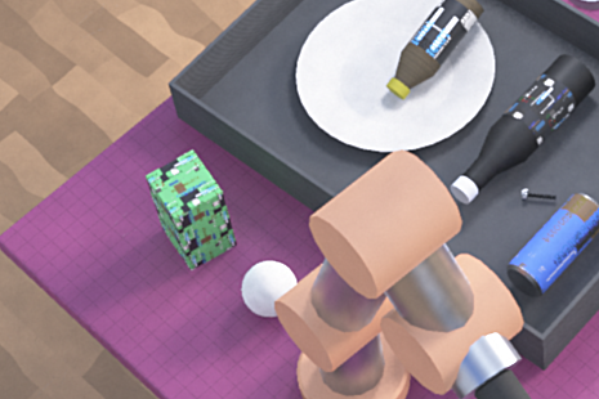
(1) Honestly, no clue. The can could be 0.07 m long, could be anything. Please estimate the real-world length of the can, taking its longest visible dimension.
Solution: 0.14 m
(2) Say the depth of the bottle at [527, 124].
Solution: 2.52 m
